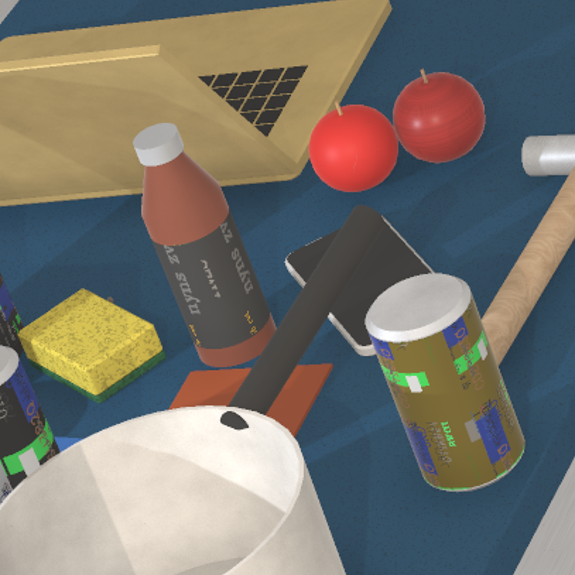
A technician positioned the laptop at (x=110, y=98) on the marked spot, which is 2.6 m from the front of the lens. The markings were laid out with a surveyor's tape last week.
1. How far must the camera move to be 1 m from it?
1.6 m
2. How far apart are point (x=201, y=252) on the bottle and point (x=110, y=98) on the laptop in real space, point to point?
0.17 m
